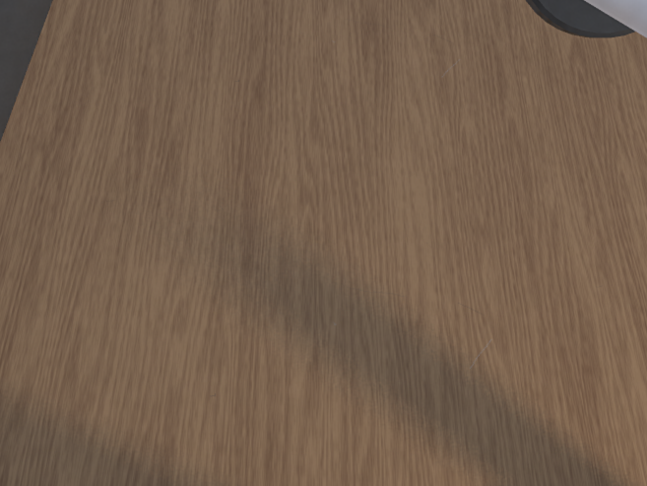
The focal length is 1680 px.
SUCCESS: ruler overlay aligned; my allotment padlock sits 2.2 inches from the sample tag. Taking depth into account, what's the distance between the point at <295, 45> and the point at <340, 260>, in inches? The direct distance between the point at <295, 45> and the point at <340, 260> works out to 10 inches.
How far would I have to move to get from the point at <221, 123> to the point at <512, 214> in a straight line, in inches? Measured point to point, the point at <221, 123> and the point at <512, 214> are 8.5 inches apart.
